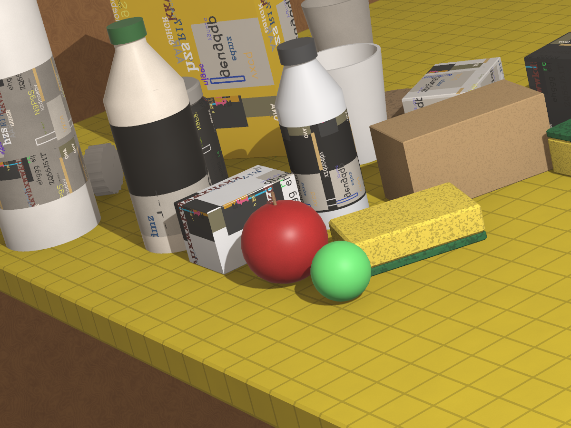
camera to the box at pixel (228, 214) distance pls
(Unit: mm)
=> 1188 mm.
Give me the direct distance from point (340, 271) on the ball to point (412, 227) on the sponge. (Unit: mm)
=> 80 mm.
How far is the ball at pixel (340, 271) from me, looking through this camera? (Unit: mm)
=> 1070 mm.
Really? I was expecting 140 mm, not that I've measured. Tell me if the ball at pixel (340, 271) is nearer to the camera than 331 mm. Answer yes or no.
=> No.
